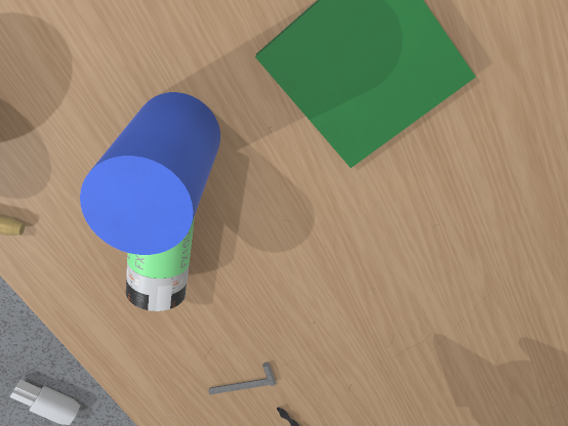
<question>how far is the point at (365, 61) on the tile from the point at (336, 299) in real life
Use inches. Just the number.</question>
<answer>5.6</answer>
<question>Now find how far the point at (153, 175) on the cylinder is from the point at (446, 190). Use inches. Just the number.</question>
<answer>6.3</answer>
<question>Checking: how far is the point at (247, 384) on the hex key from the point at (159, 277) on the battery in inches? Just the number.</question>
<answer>4.6</answer>
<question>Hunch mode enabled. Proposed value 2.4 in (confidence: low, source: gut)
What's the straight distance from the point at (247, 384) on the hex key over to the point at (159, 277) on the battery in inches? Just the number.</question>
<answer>4.6</answer>
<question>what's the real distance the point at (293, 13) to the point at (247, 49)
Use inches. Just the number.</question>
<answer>1.1</answer>
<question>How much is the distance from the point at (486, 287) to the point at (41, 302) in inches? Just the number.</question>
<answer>10.5</answer>
